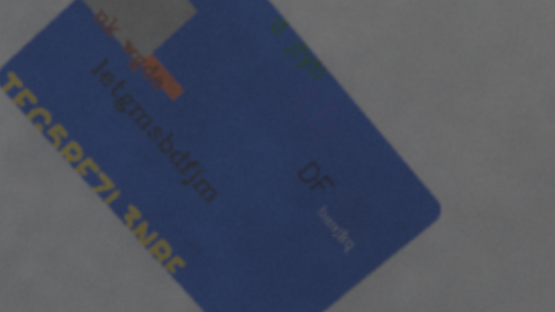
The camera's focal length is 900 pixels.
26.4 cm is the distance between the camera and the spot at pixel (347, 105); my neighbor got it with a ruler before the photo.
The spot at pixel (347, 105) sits 26.4 cm from the camera.
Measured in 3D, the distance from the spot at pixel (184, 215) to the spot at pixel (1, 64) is 6.8 cm.
